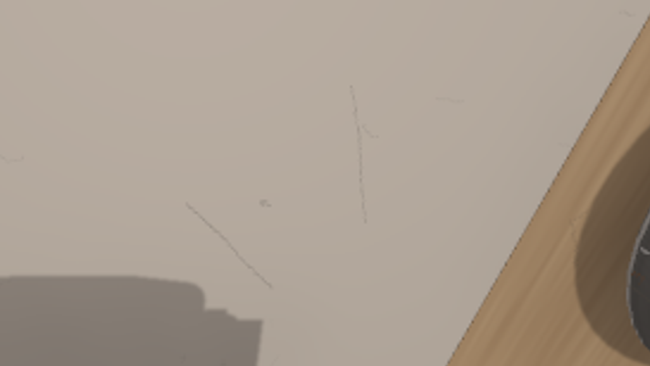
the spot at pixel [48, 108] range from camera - 9.4 centimetres
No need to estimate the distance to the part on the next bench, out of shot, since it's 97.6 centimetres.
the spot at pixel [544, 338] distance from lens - 15.6 centimetres
